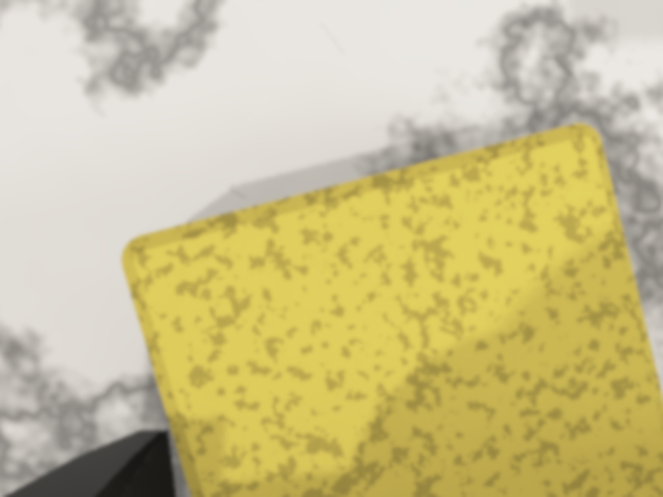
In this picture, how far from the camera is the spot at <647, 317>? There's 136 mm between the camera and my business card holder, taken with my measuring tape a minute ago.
129 mm

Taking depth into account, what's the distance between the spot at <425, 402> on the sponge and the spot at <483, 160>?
32 mm

